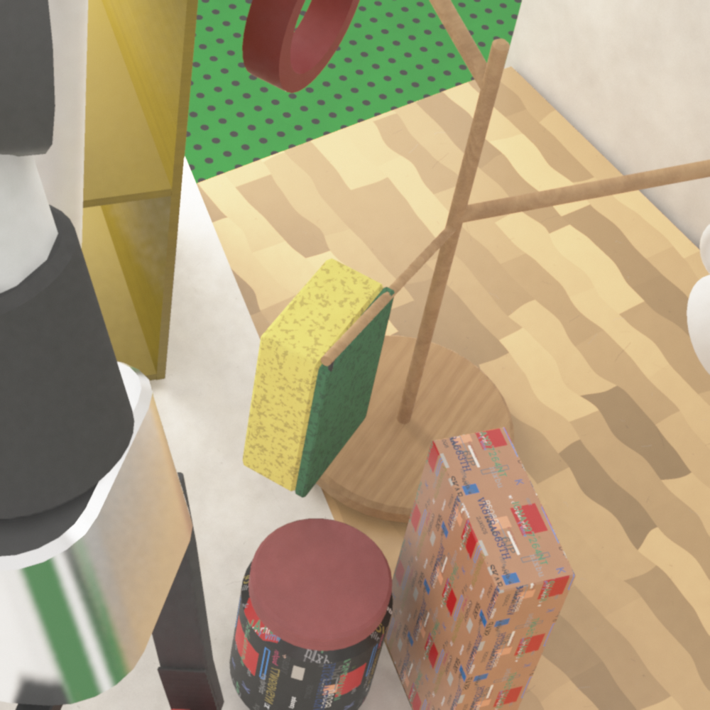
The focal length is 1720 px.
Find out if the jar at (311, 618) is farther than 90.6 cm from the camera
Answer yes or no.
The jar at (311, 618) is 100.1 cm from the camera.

Yes.

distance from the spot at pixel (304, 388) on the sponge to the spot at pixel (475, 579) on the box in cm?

14.4 cm.

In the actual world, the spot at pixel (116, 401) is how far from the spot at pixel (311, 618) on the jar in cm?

45.4 cm.

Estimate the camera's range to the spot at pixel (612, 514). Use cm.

122.7 cm.

